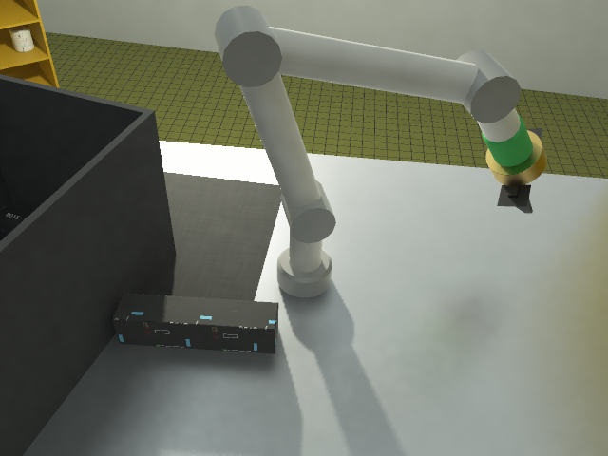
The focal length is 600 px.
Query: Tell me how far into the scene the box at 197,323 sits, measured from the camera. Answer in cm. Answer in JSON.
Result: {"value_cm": 65.6}
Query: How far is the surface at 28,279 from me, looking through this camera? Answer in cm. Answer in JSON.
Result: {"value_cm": 52.5}
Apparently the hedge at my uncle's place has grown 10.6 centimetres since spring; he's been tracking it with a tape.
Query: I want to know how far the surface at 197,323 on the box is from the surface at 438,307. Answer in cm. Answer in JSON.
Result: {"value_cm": 30}
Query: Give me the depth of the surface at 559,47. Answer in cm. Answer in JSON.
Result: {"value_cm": 287}
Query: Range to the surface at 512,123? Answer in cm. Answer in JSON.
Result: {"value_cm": 63.7}
